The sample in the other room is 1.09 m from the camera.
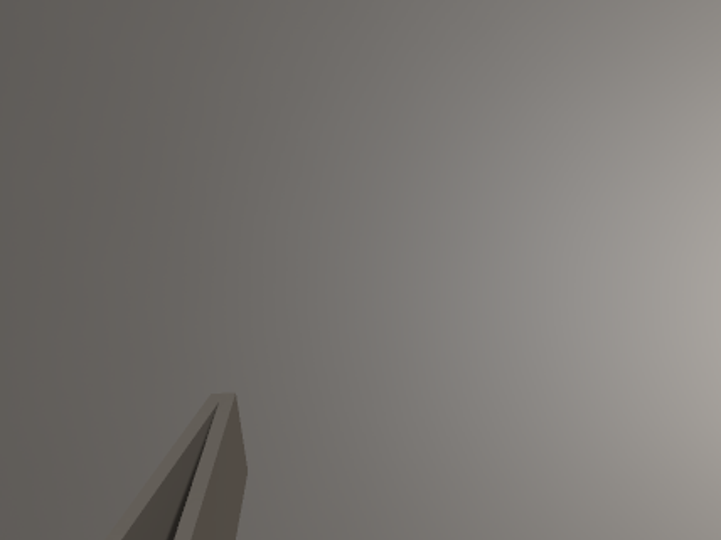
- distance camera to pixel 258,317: 0.33 m.
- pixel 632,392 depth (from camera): 0.3 m.
